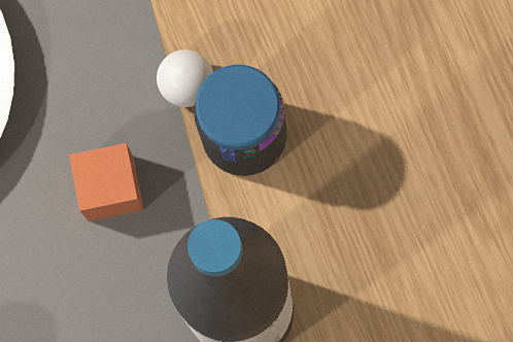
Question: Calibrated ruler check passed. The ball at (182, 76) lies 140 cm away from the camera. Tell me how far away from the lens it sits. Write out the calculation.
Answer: Depth ≈ 140.0 cm (as stated)
So the depth is 140.0 cm.
